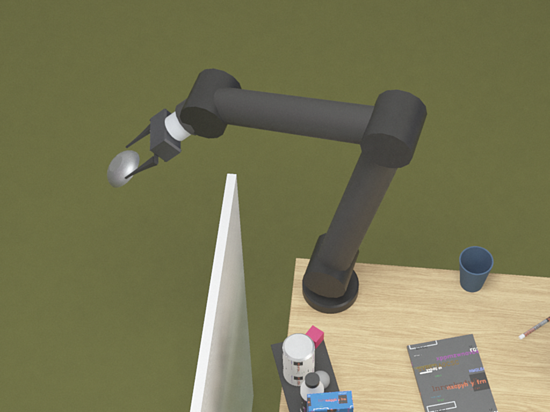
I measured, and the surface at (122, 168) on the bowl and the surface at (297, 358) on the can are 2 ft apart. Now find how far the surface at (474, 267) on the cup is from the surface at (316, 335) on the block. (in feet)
1.7 ft.
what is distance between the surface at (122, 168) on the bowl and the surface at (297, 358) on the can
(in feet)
2 ft.
